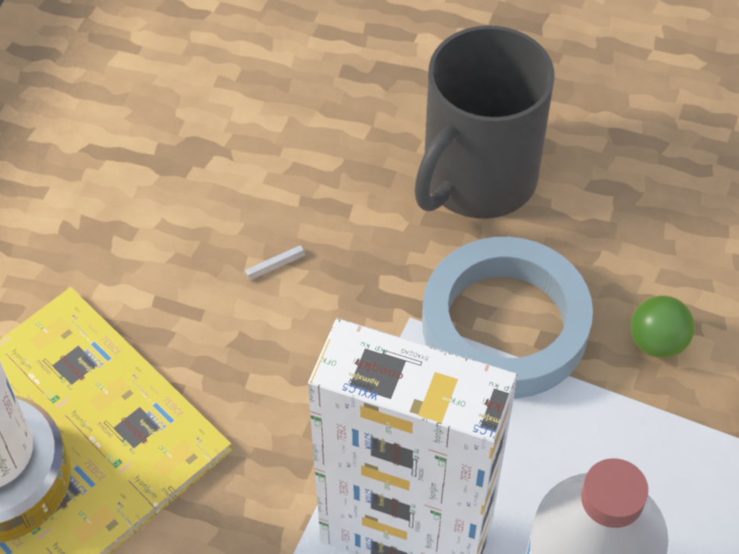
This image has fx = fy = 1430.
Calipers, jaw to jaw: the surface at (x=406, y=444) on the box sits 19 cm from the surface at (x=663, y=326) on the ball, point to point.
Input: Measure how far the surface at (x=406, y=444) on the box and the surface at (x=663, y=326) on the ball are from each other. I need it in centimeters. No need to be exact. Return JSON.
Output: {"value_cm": 19}
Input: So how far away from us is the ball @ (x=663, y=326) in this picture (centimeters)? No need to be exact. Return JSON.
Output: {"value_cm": 67}
